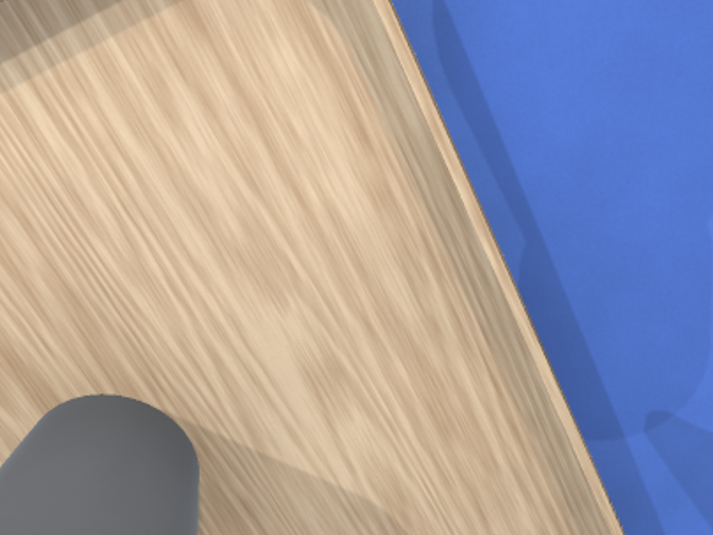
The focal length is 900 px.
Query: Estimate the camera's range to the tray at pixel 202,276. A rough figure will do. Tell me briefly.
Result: 24cm from the camera.
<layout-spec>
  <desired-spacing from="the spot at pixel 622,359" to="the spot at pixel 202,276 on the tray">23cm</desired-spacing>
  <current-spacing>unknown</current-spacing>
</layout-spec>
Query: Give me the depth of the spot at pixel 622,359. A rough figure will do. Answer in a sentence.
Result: The spot at pixel 622,359 sits about 25cm away.
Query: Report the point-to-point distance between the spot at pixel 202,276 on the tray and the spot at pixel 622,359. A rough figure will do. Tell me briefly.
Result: Roughly 12cm in a straight line.
